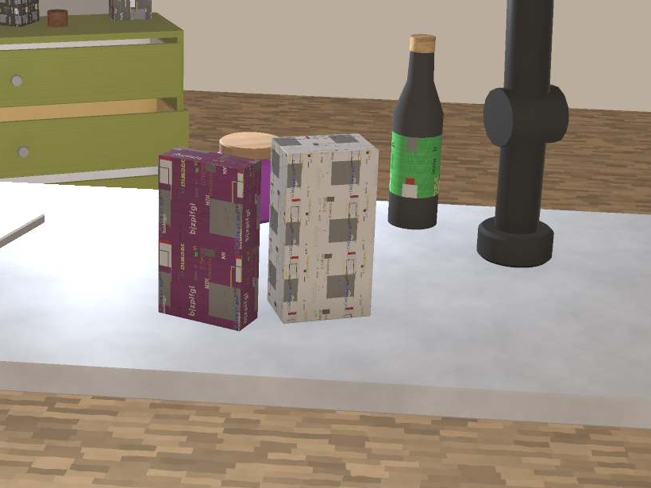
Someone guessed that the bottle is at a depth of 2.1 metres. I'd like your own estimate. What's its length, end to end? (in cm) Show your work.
Distance from the camera ≈ 152.3 cm
Endpoints: (411, 229), (423, 34)
Apparent size = √((423 − 411)² + (229 − 34)²) = 195 px
Focal length ≈ 1280 px
Physical size = distance from the camera × apparent size ÷ focal length = 152.3 × 195 ÷ 1280 = 23.2 cm
